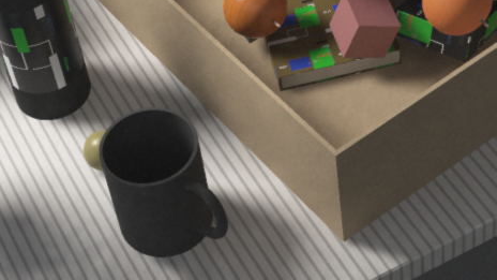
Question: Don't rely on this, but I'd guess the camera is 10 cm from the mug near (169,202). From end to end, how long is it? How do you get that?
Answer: Distance from the camera ≈ 117.4 cm
Opposite edges: (133, 111), (184, 252)
Size in pixels = sqrt((184 - 133)^2 + (252 - 111)^2) = 150 px
Focal length ≈ 1350 px
Physical size = distance from the camera * size in pixels / focal length = 117.4 * 150 / 1350 = 13.0 cm
